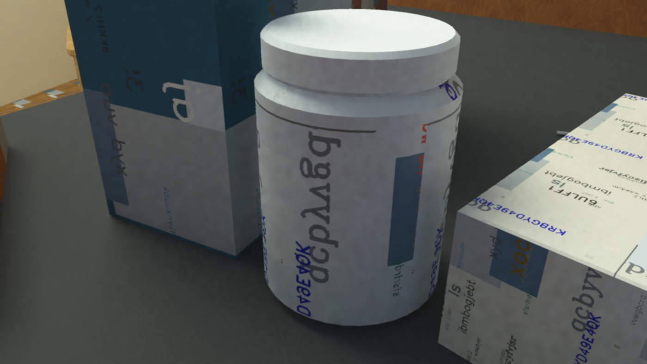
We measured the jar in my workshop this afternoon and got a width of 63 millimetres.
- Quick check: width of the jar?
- The true width of the jar is 63 millimetres.
